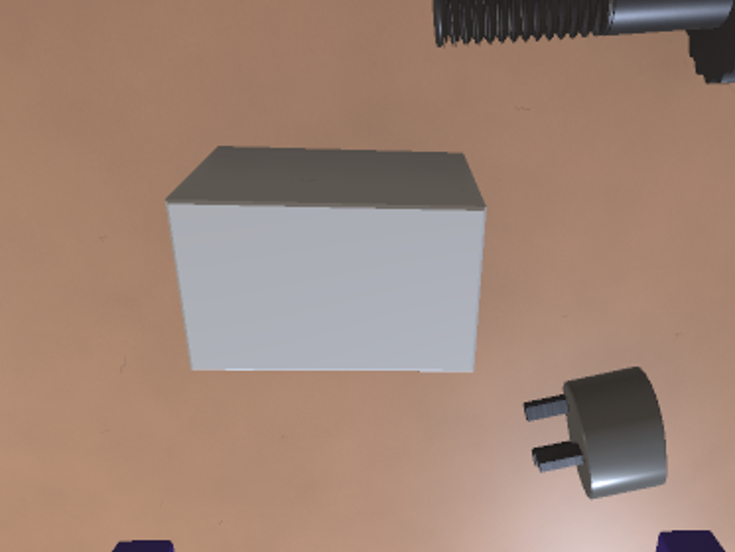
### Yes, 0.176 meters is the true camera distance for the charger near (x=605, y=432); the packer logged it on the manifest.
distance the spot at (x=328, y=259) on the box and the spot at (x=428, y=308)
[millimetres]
22 mm

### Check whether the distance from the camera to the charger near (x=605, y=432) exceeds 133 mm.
Yes

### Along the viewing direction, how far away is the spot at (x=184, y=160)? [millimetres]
181 mm

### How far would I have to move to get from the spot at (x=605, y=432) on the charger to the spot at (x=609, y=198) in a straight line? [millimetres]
61 mm

